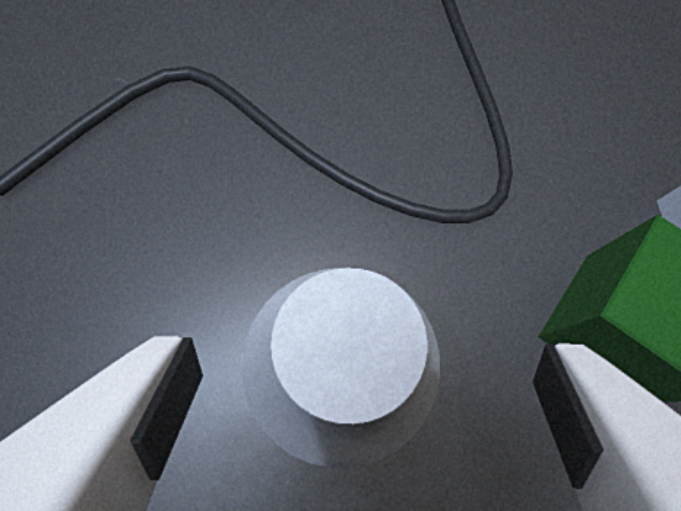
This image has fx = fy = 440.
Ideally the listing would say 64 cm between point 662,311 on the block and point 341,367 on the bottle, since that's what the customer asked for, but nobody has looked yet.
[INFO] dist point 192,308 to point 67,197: 8 cm.
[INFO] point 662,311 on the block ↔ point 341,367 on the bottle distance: 14 cm.
